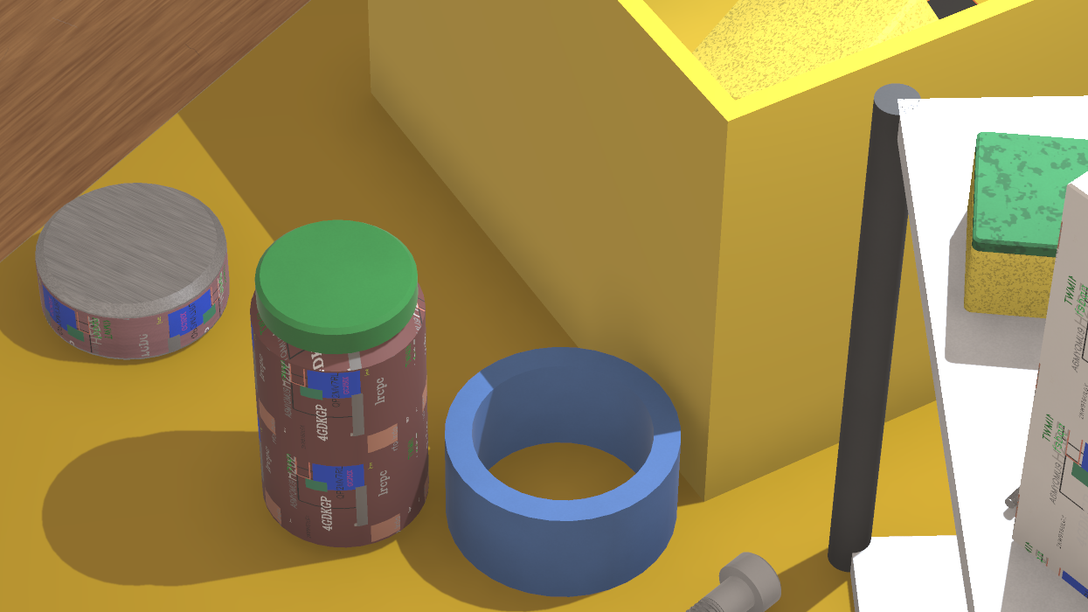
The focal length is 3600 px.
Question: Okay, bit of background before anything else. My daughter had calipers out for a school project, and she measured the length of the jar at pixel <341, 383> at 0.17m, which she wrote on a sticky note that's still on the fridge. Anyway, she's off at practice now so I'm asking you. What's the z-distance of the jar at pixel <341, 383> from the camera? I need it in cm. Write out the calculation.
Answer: Actual span = 17.0 cm, as given
Edges: (335, 219), (343, 546)
Span in the image = sqrt((343 - 335)^2 + (546 - 219)^2) = 327 px
Distance from the camera = focal length * actual span / span in the image = 3600 * 17.0 / 327 = 187.2 cm
